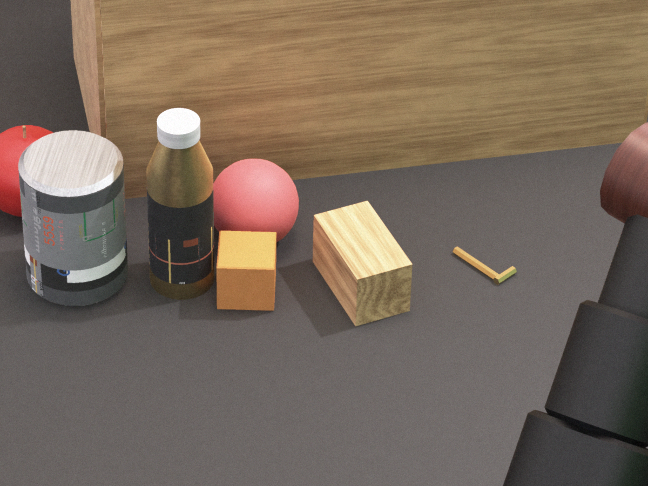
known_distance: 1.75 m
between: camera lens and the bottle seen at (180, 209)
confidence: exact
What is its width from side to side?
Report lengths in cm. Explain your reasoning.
Depth ~ 175.0 cm (your figure)
Edges: (147, 204), (213, 203)
Size in the image = sqrt((213 - 147)**2 + (204 - 203)**2) = 66 px
Focal length ~ 2460 px
Real size = depth * size in the image / focal length = 175.0 * 66 / 2460 = 4.7 cm
